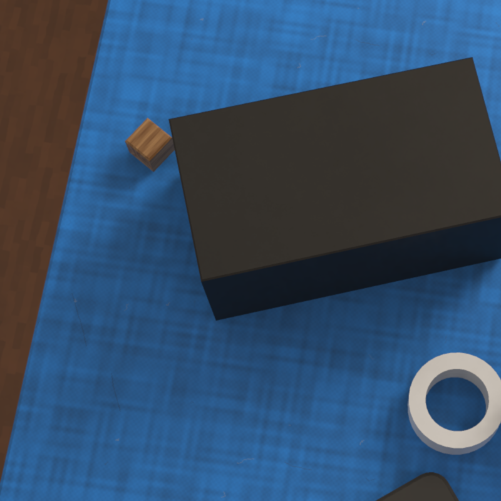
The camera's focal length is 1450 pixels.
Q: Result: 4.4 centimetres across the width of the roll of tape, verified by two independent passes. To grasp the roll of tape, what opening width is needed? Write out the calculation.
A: Actual size = 4.4 cm (given)
There's nothing to calculate: the width is 4.4 cm.
